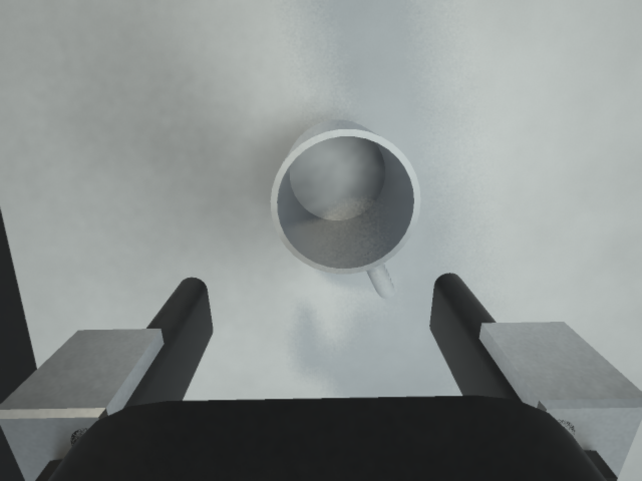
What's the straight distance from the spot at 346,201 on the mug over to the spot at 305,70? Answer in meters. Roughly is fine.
0.09 m
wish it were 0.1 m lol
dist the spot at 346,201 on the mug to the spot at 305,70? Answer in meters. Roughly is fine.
0.09 m
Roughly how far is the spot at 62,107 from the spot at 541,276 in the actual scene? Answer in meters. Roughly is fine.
0.35 m
